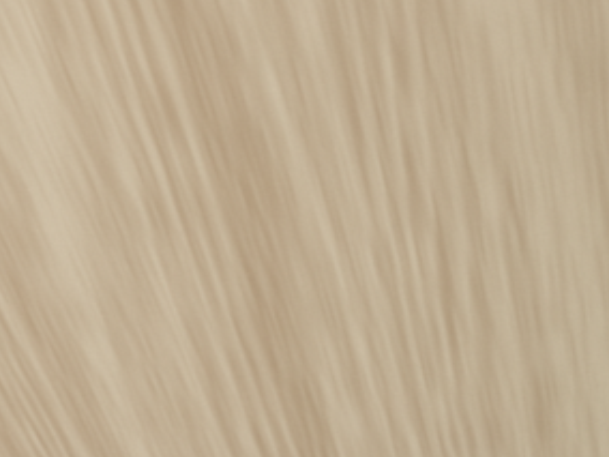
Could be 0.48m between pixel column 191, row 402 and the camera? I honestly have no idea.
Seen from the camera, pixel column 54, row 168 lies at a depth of 0.45m.
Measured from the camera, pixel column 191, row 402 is 0.53m away.
